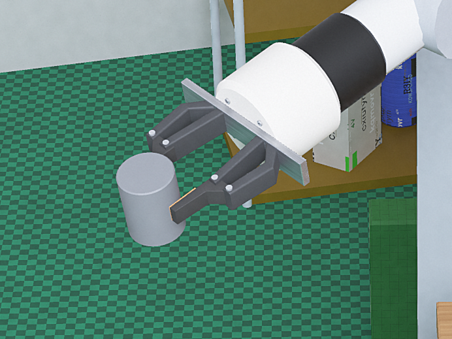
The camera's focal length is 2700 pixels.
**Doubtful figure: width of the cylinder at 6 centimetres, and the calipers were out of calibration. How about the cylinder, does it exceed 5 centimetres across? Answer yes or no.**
No.

